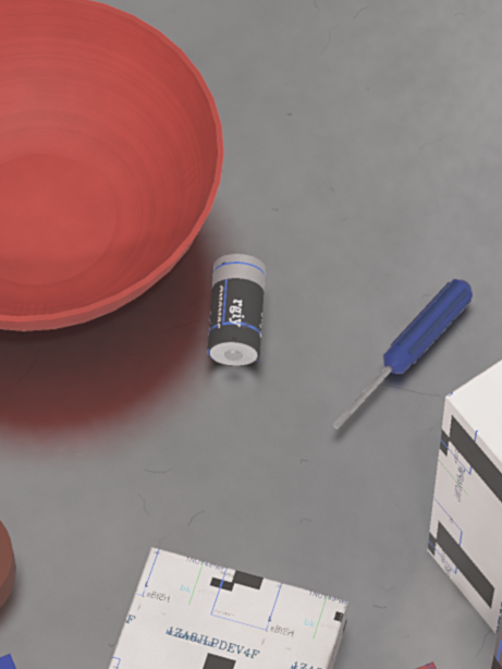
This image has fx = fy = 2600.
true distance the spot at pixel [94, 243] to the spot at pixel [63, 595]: 19.2 cm
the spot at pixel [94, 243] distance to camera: 132.4 cm
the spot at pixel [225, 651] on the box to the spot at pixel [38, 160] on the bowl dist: 29.9 cm
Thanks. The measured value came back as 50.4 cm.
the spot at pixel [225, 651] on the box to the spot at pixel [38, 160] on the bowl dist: 50.4 cm
